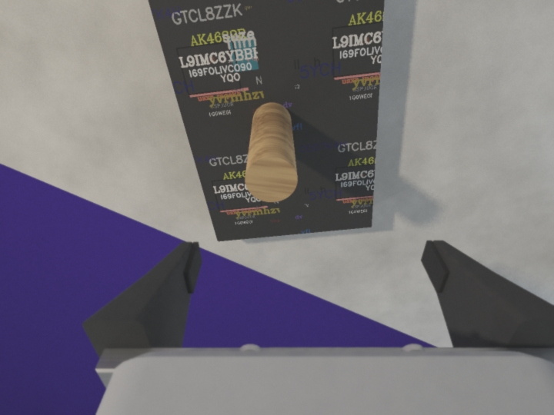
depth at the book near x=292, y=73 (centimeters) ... 22.2
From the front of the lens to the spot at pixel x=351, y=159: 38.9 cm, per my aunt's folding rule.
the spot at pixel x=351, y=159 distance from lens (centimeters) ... 38.9
